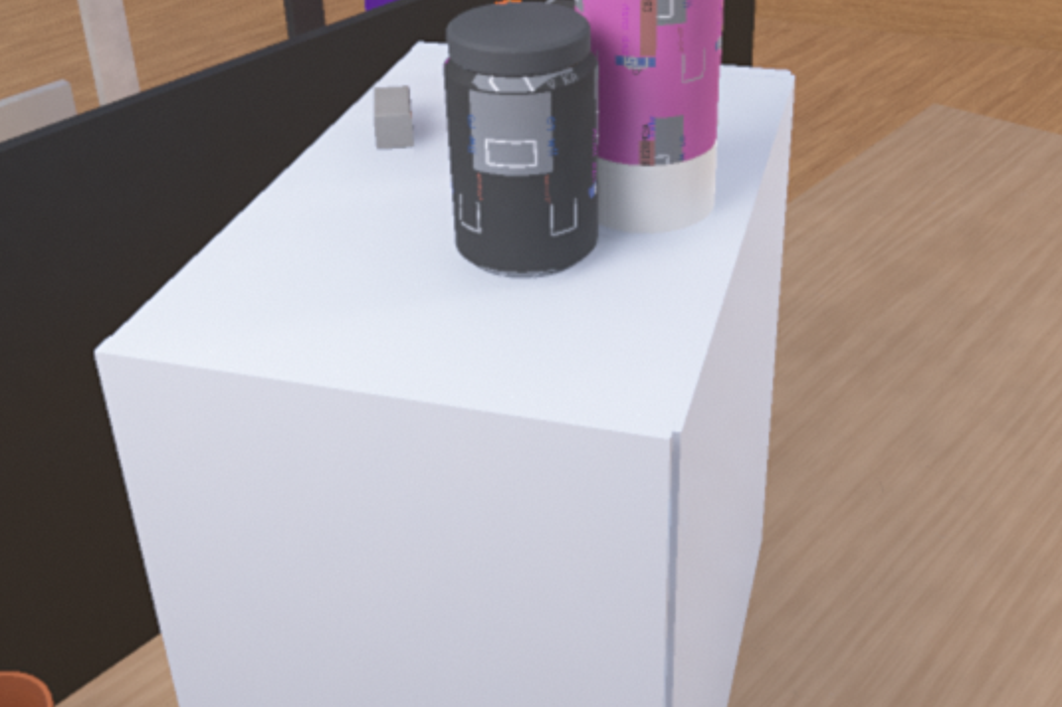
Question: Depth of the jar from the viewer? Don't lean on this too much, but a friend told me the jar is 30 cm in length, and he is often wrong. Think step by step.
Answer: True span ≈ 13.6 cm
Endpoints: (517, 2), (525, 277)
Span in the image = √((525 - 517)² + (277 - 2)²) = 275 px
Focal length ≈ 1290 px
Distance = focal length · true span / span in the image = 1290 · 13.6 / 275 = 63.8 cm
